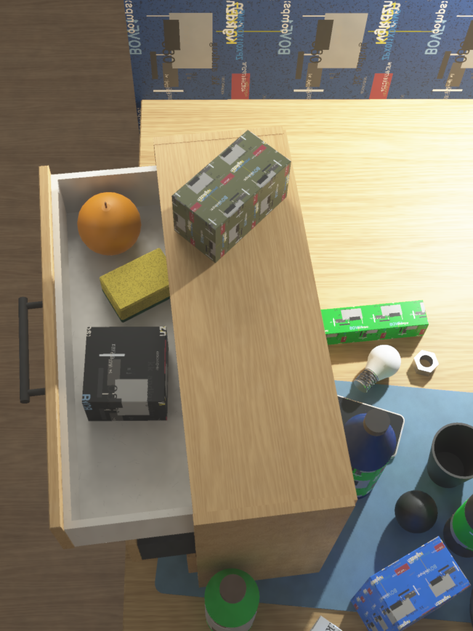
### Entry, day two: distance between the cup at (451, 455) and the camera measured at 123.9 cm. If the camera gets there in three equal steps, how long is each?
It works out to 41.3 cm.

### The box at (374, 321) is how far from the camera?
129.8 cm.

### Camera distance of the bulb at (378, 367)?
It's 126 cm away.

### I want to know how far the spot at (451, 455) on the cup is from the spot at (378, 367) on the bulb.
It comes to 16.2 cm.

